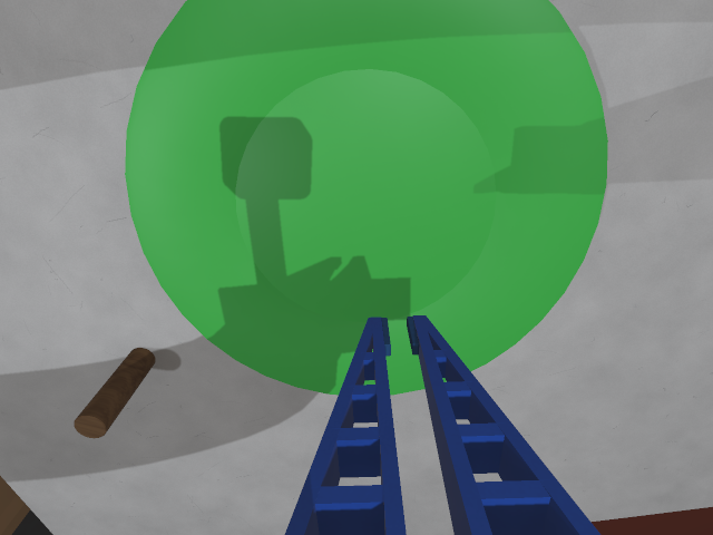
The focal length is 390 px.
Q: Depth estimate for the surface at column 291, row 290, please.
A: 24.7 centimeters
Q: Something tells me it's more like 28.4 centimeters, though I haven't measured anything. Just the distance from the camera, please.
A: 24.7 centimeters
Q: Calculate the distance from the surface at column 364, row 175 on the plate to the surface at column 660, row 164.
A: 16.4 centimeters
